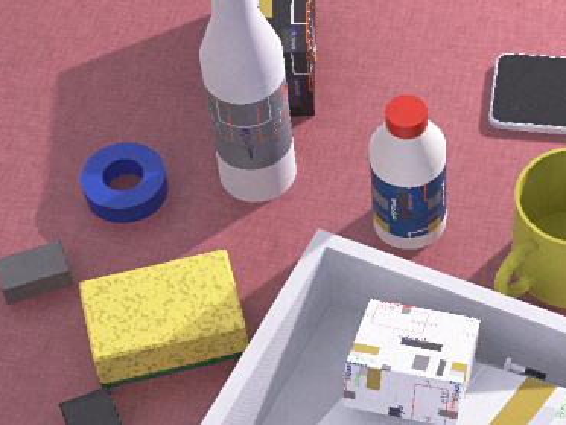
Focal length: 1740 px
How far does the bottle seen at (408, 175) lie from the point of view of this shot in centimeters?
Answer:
124.1 centimetres
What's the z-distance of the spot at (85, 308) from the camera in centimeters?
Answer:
125.2 centimetres
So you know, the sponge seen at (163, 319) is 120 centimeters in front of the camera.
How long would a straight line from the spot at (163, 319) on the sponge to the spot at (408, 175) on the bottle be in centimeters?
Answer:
19.6 centimetres
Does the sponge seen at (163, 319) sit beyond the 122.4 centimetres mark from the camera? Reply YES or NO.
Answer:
NO
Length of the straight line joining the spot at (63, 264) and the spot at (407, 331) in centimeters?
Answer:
27.4 centimetres
